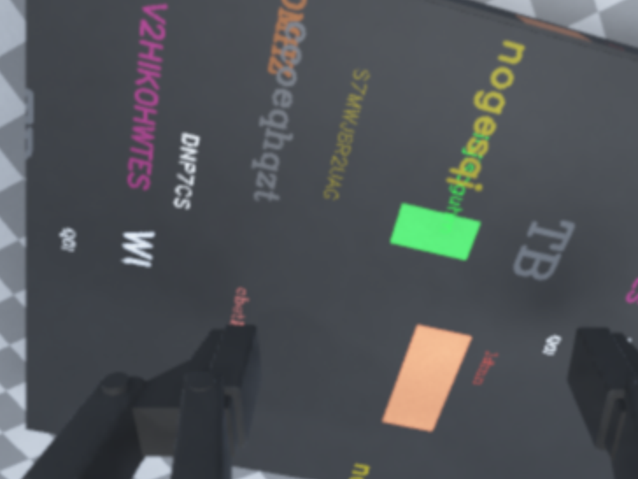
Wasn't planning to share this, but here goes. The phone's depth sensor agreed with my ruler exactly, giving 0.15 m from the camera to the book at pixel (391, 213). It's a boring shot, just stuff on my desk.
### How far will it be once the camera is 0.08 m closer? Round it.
0.07 m

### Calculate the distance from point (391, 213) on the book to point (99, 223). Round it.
0.07 m

